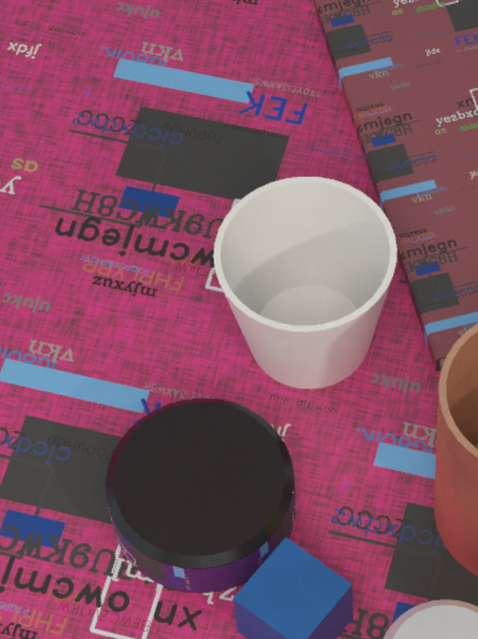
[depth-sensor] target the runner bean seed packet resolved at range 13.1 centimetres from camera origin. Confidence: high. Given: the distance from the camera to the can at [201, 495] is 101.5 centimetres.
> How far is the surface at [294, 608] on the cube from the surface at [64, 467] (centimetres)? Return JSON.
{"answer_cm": 14.5}
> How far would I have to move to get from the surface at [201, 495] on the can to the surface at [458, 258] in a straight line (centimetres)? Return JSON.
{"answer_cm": 18.3}
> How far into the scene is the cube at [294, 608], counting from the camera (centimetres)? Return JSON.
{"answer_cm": 98.3}
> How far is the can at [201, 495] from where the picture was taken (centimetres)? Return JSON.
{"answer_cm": 101.5}
